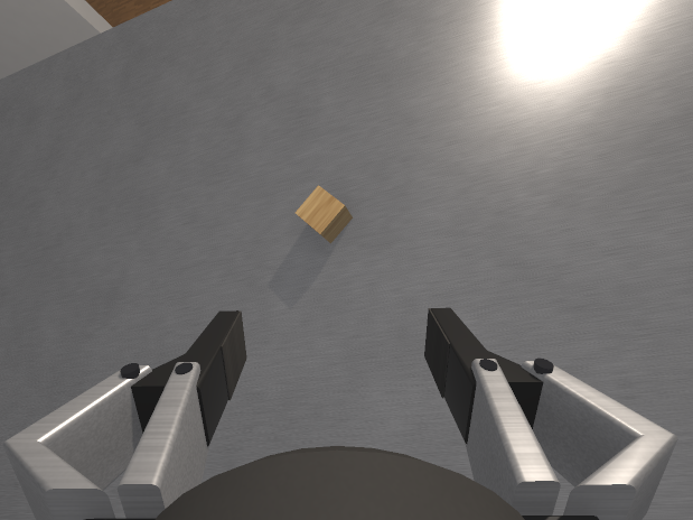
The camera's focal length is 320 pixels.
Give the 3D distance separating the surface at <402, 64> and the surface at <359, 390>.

Approximately 35.5 cm.

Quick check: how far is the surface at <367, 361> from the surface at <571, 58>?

Looks like 35.7 cm.

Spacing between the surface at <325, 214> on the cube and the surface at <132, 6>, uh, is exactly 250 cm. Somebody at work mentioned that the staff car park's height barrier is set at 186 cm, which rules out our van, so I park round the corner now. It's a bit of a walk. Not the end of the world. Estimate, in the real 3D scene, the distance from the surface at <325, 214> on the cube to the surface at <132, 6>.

I get 250 cm.

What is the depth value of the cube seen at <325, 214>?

It's 30.6 cm away.

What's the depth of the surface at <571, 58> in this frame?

The camera is 31.9 cm from the surface at <571, 58>.

